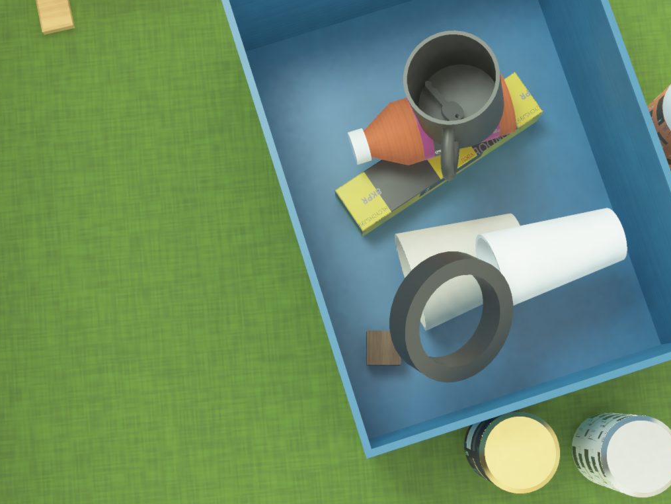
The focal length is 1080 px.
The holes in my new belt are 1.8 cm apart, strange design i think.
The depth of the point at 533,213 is 102.2 cm.
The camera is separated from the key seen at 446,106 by 91.8 cm.
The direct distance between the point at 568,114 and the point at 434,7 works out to 16.6 cm.
